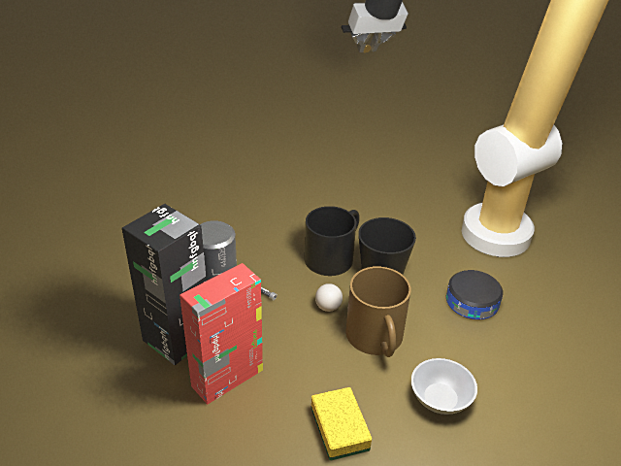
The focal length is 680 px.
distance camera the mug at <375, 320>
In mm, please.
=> Approx. 949 millimeters
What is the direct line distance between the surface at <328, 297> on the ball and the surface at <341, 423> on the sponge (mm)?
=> Approx. 221 millimeters
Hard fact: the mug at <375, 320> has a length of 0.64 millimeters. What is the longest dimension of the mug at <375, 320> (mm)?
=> It looks closer to 128 millimeters, so I'd double-check that 0.64 millimeters.
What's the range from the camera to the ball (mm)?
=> Approx. 1032 millimeters
